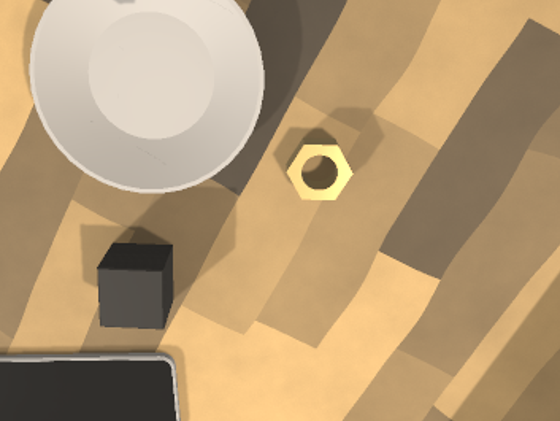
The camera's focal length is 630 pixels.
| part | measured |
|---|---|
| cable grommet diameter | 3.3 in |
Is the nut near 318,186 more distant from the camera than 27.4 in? nope
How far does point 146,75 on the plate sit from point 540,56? 10.3 in
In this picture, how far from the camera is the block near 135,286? 16.7 in
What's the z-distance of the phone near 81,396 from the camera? 19.6 in
